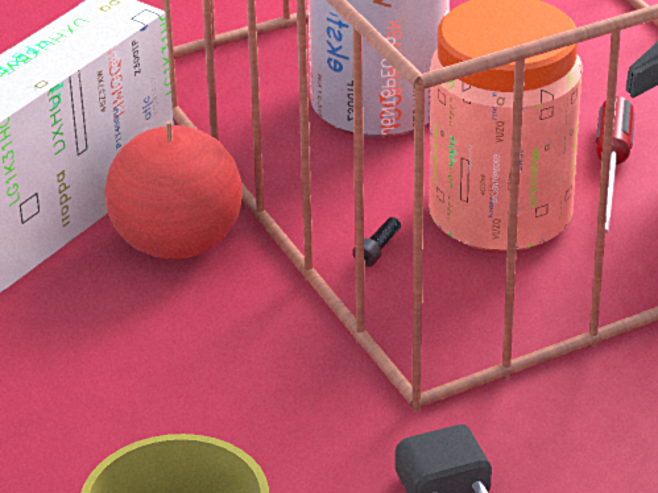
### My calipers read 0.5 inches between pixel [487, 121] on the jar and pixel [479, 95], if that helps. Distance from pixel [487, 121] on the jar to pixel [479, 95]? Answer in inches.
0.5 inches

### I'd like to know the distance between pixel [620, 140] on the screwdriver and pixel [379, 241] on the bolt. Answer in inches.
approx. 5.5 inches

